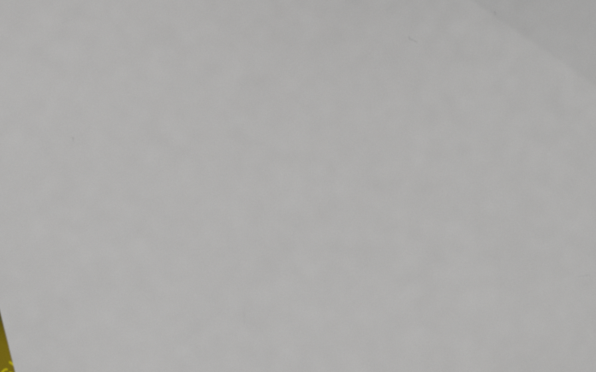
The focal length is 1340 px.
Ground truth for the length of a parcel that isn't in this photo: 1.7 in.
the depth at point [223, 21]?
About 12.1 in.
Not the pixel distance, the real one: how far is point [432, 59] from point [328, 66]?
Just about 0.9 in.
